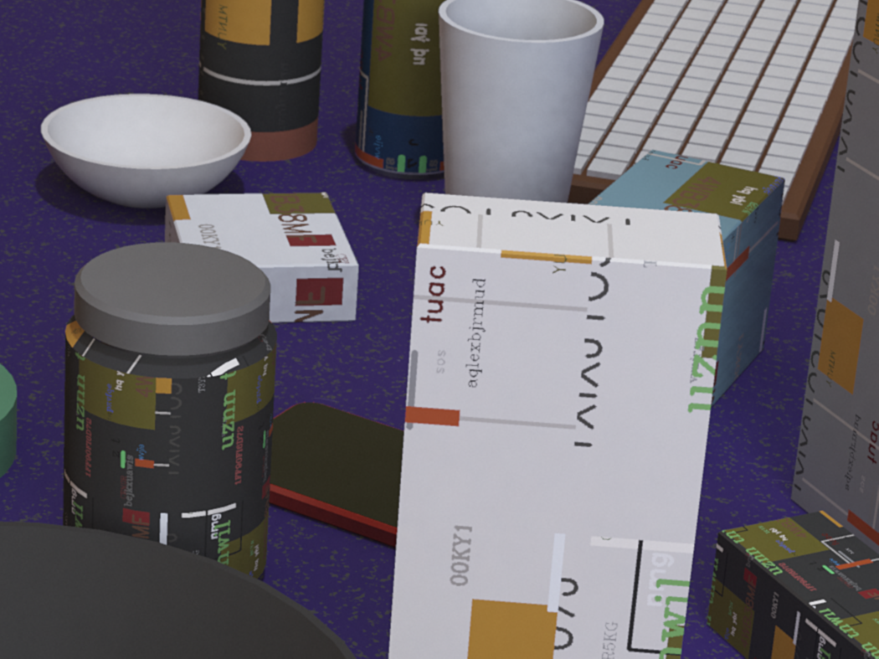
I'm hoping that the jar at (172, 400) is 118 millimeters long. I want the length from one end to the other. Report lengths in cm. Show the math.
Distance from the camera ≈ 95.7 cm
Endpoints: (161, 541), (175, 243)
Span in the image = sqrt((175 - 161)^2 + (541 - 243)^2) = 298 px
Focal length ≈ 2810 px
Real span = distance from the camera * span in the image / focal length = 95.7 * 298 / 2810 = 10.1 cm
